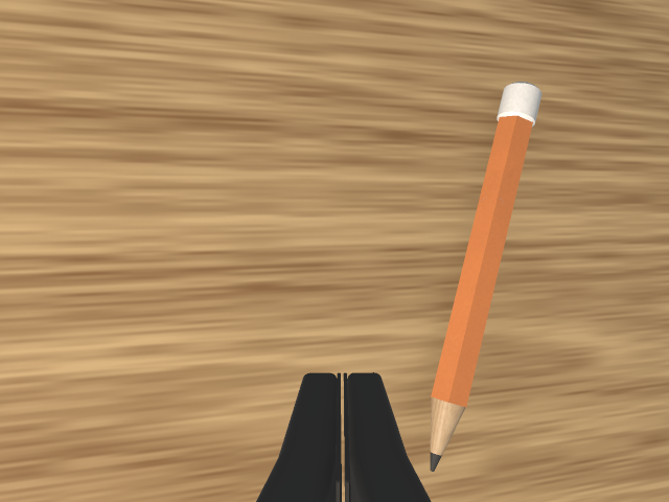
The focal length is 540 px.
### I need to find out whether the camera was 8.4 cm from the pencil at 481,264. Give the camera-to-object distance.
The pencil at 481,264 sits 14.3 cm from the camera.

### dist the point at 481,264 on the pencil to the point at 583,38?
Straight-line distance, the point at 481,264 on the pencil to the point at 583,38: 8.6 cm.

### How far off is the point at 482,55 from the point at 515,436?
Measured point to point, the point at 515,436 and the point at 482,55 are 11 cm apart.

